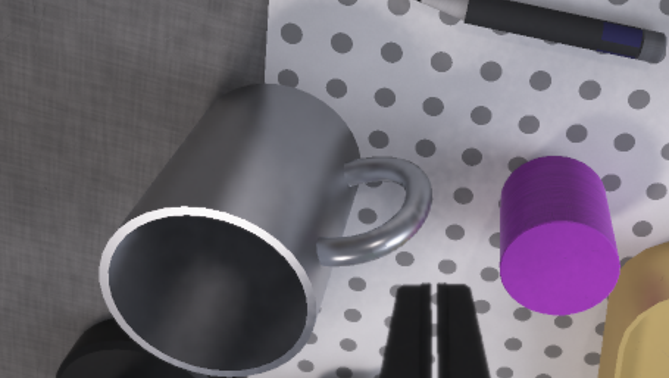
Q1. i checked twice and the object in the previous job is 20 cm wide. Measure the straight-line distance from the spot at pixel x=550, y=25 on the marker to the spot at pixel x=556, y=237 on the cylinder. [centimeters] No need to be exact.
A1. 8

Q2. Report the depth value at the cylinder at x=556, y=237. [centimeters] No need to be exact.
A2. 28

